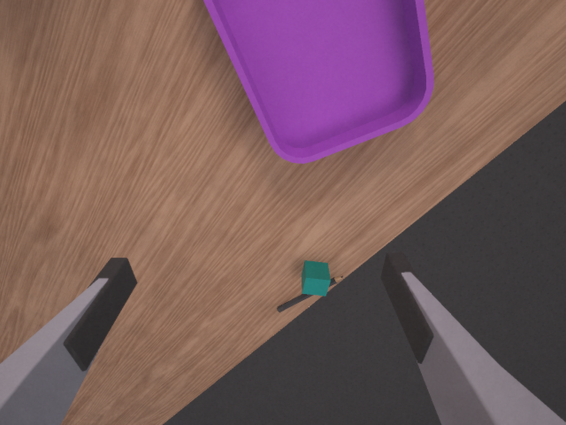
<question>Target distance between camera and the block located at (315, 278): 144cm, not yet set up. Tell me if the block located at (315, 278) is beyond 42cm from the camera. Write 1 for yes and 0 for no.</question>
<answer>0</answer>
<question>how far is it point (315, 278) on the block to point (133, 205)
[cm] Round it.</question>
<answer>18cm.</answer>
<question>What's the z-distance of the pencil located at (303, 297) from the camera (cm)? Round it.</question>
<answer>31cm.</answer>
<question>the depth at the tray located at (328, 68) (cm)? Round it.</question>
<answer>19cm.</answer>
